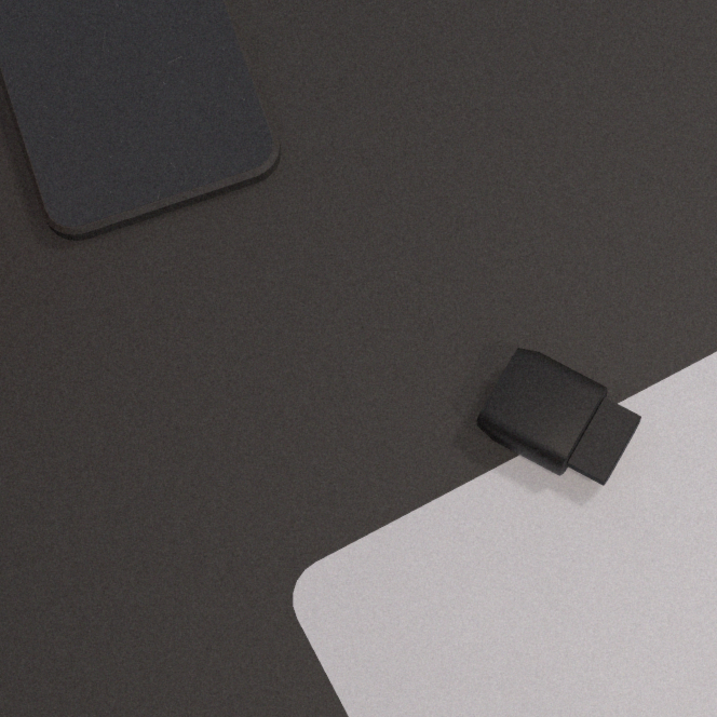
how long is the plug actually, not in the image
About 4.3 centimeters
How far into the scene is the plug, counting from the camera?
About 55.7 centimeters
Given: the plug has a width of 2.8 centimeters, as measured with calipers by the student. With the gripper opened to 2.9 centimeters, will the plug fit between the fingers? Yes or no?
Yes
